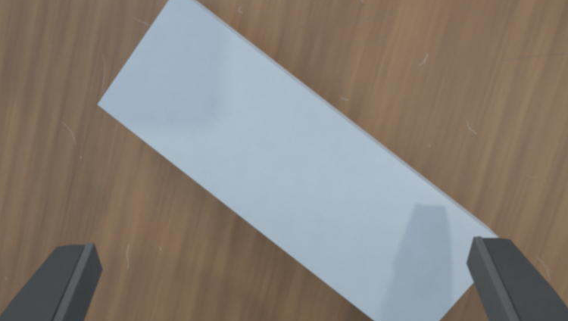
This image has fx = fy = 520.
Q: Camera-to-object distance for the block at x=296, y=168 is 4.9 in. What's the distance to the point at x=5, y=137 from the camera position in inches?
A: 6 in
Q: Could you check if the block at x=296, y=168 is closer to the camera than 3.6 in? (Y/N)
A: N
